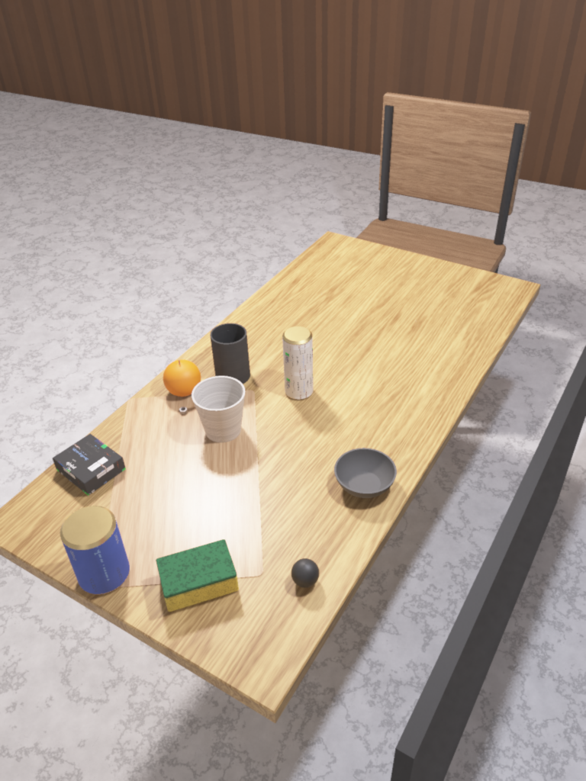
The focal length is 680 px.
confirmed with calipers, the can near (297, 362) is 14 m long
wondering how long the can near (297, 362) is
Roughly 13.8 cm. The 14 m figure must have the wrong number or unit.

